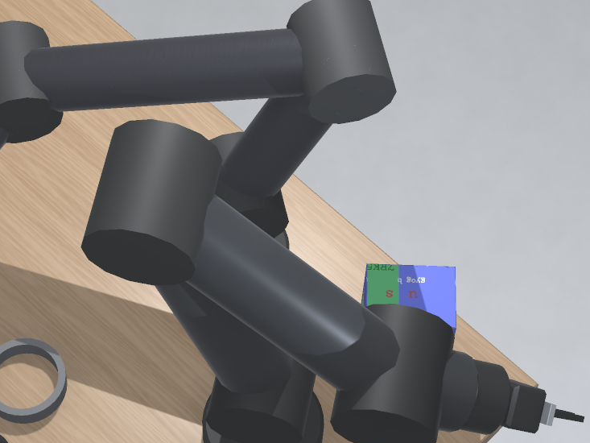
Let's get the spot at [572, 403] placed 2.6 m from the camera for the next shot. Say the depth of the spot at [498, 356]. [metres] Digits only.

2.13

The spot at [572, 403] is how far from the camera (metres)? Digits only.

2.8

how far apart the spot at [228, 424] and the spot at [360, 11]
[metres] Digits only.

0.44

